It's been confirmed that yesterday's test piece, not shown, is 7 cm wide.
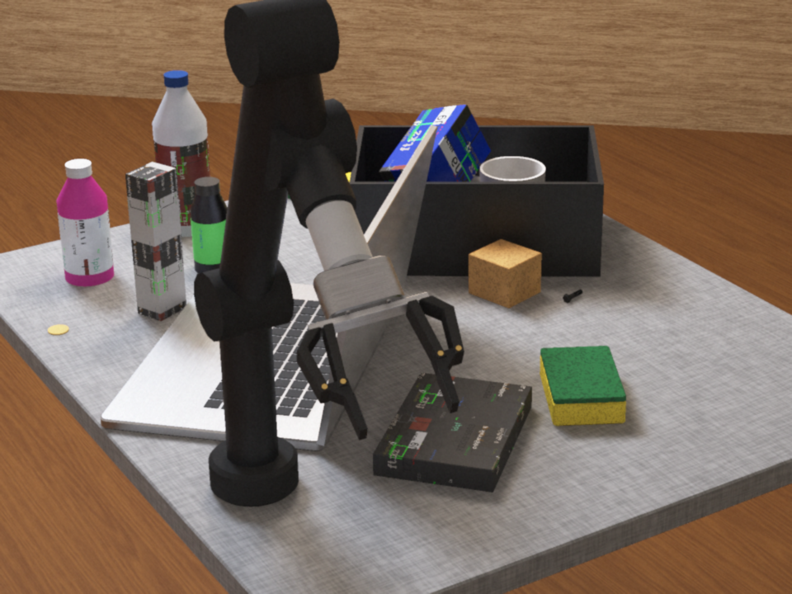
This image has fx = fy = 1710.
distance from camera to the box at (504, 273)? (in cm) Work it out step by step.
Real size ~ 8.4 cm
Edges: (469, 273), (540, 273)
Size in pixels = 540 - 469 = 71 px
Distance = focal length * real size / size in pixels = 1710 * 8.4 / 71 = 202.3 cm
